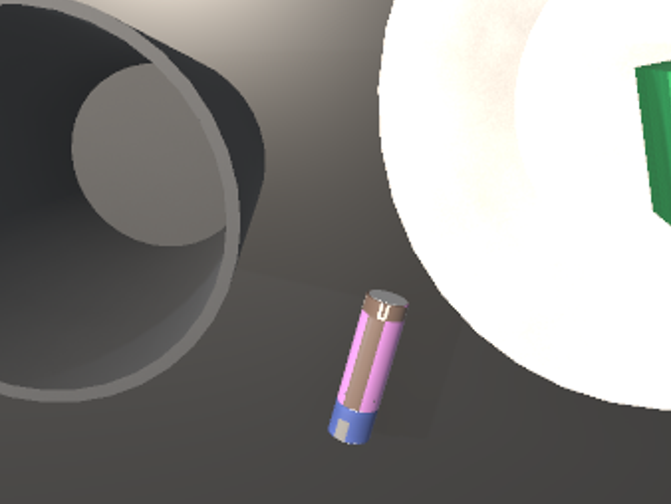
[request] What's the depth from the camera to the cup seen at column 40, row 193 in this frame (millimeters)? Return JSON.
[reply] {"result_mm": 270}
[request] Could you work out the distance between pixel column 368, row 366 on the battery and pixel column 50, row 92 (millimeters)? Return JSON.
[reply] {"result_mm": 123}
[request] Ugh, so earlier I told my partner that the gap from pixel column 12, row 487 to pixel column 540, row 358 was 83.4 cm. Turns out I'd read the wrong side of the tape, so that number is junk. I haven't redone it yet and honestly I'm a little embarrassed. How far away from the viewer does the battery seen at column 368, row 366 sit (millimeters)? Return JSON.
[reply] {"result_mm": 280}
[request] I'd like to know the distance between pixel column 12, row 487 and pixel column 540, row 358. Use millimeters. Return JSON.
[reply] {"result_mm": 193}
